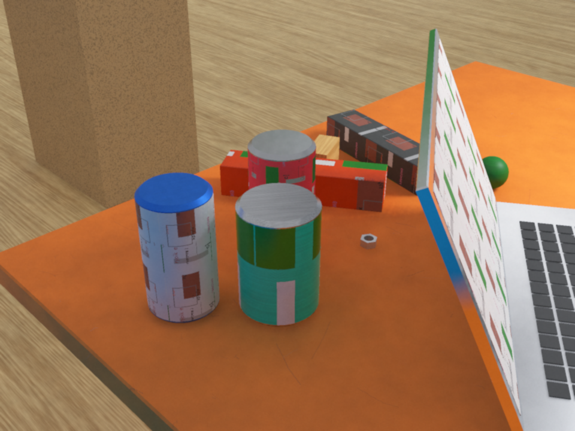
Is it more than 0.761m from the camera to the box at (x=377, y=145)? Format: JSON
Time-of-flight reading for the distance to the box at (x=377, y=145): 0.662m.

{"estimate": false}

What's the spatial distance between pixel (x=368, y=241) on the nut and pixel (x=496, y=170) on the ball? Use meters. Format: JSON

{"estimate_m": 0.155}

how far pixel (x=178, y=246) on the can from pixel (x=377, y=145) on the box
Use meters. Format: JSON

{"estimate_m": 0.284}

